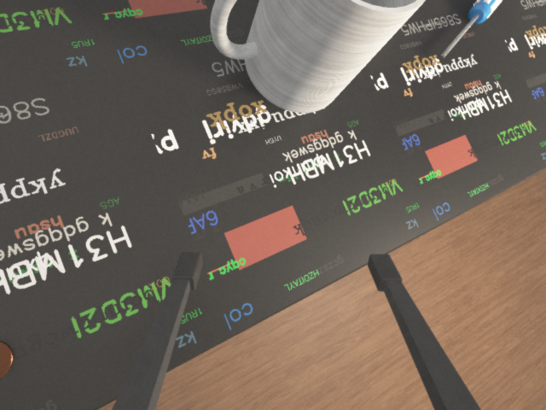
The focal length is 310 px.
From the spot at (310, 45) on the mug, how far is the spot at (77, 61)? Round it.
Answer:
Approx. 16cm
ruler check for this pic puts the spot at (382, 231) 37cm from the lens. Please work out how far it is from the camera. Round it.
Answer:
37cm
